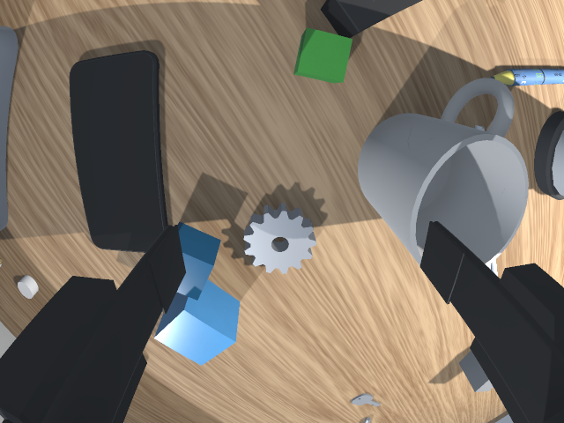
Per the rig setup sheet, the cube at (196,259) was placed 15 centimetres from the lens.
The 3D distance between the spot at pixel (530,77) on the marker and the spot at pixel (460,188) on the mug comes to 10 centimetres.
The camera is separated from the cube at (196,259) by 15 centimetres.
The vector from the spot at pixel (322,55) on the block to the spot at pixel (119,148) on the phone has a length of 12 centimetres.
